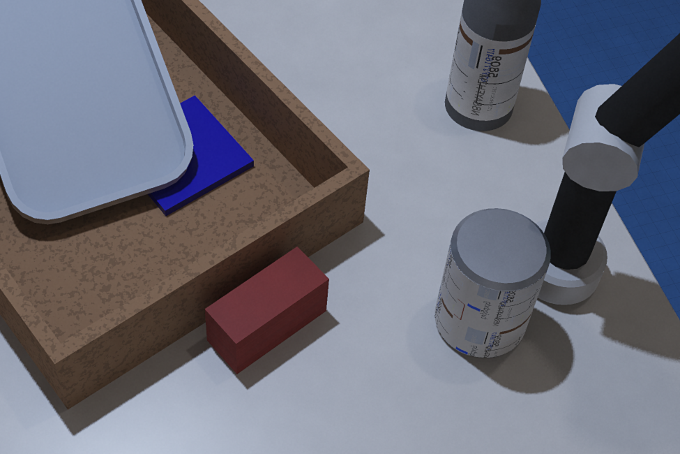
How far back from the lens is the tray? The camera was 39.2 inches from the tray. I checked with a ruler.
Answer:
The tray has a depth from the camera of 39.2 inches.
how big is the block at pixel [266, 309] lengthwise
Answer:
The span of the block at pixel [266, 309] along its longest direction is 3.8 inches.
